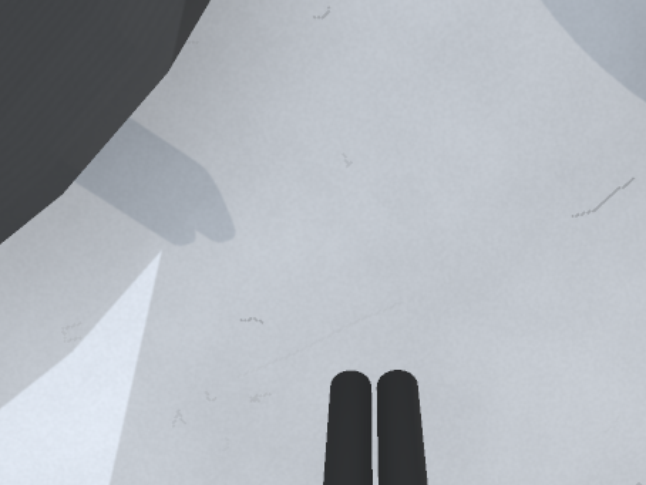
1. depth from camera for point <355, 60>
Somewhere near 126 mm.
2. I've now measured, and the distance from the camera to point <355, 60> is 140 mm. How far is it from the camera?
Depth: 140 mm.
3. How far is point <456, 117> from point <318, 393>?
It comes to 59 mm.
